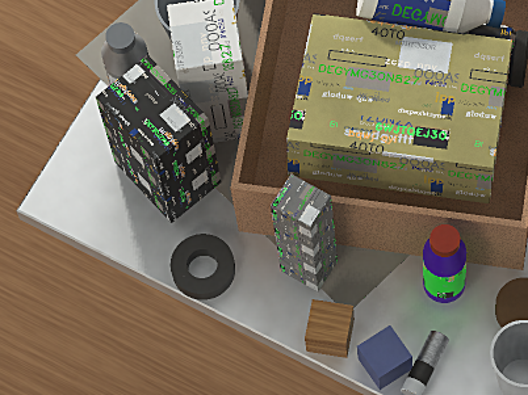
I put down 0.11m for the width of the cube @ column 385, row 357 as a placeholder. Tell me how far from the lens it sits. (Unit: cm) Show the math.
True size ≈ 4.5 cm
Edges: (366, 369), (404, 344)
Size in pixels = √((404 - 366)² + (369 - 344)²) = 45 px
Focal length ≈ 2480 px
Depth = focal length · true size / size in pixels = 2480 · 4.5 / 45 = 248.0 cm
